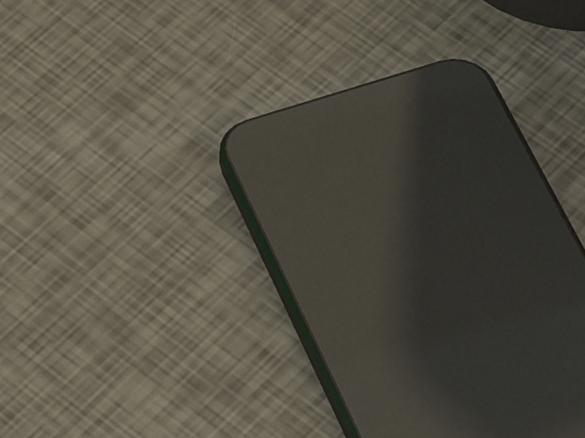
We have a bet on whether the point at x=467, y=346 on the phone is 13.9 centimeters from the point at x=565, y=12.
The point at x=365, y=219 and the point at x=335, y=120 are 3.3 centimeters apart.
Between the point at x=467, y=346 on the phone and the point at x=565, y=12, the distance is 11.3 centimeters.
